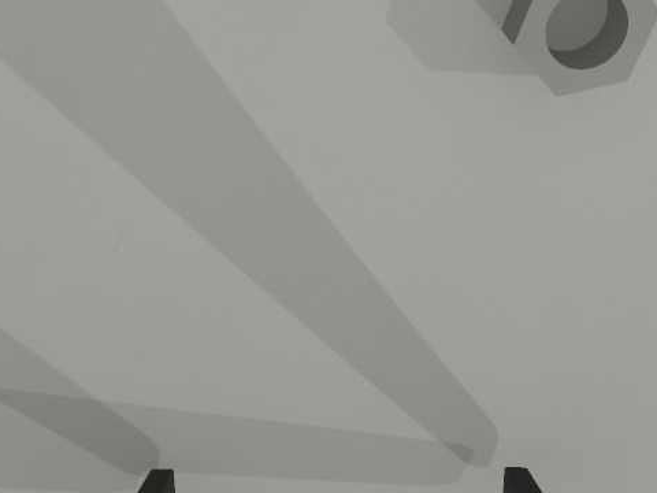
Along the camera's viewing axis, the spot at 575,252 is 10.5 centimetres out.
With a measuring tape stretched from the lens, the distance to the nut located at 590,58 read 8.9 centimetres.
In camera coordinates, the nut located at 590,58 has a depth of 8.9 centimetres.
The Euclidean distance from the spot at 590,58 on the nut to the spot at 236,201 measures 4.3 centimetres.
